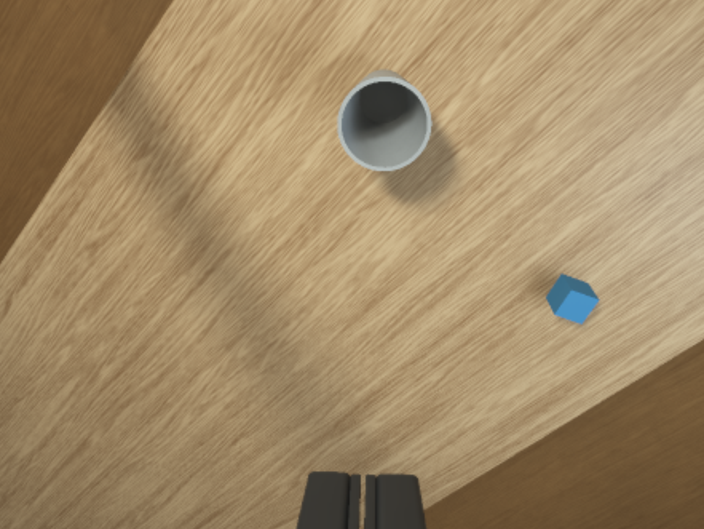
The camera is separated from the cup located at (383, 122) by 17.6in.
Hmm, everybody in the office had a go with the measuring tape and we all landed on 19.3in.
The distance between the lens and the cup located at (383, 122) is 19.3in.
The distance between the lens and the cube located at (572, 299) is 21.4in.
